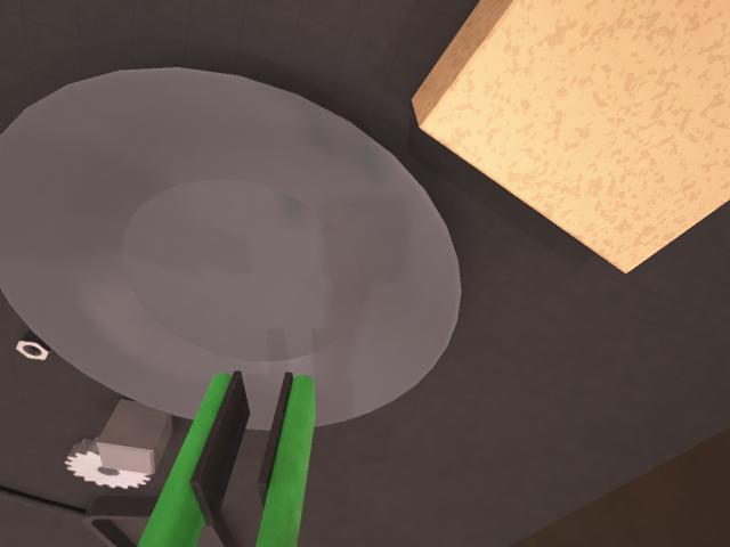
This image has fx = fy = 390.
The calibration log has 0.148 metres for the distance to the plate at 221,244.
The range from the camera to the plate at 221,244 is 0.148 metres.
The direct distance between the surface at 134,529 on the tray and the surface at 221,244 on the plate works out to 0.335 metres.
